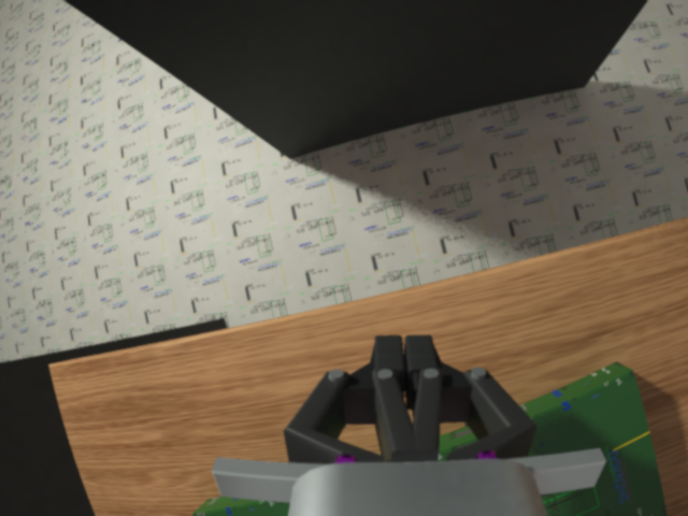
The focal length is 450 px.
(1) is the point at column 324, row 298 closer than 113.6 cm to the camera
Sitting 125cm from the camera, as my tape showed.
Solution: Nope
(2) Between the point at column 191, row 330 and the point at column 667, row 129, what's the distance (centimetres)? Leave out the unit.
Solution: 145.8
